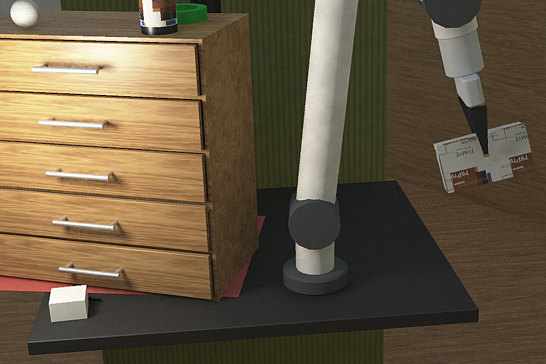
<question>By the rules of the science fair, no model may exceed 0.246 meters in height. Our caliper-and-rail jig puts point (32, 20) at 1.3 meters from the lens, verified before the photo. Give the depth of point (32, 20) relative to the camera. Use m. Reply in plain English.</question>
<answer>In camera coordinates, point (32, 20) has a depth of 1.3 m.</answer>
